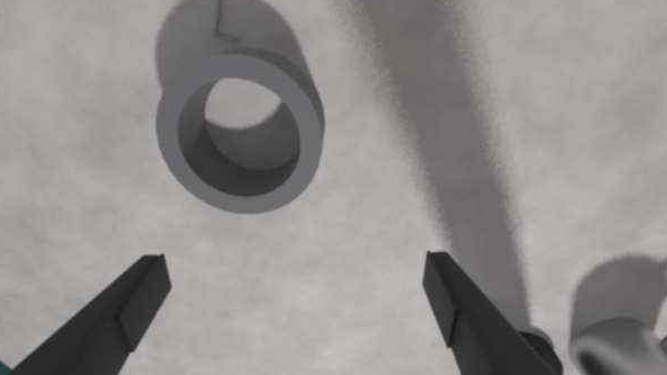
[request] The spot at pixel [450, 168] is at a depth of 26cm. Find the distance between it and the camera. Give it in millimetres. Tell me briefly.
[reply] The depth is 260 millimetres.
